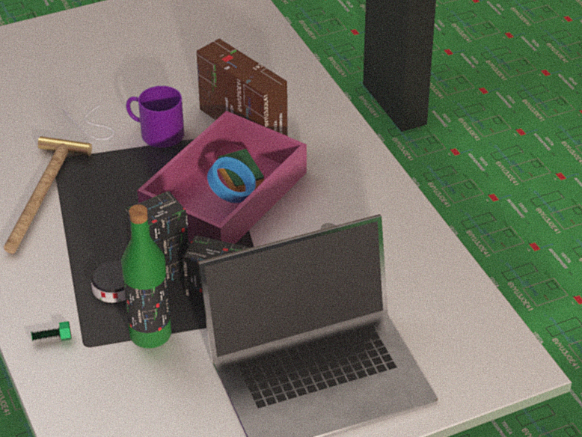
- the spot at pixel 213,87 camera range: 3.1 m.
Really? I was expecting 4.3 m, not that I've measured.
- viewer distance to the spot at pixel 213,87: 3.1 m.
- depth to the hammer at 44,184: 3 m.
